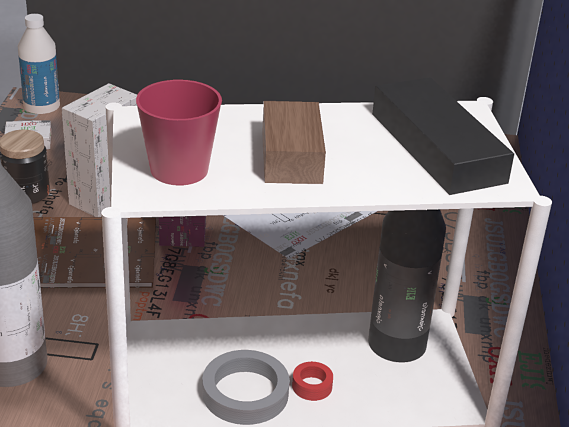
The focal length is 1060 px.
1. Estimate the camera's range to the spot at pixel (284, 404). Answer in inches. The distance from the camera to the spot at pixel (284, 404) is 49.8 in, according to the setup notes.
It's 49.8 in, as stated.
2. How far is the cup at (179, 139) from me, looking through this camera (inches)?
40.7 in from the camera.
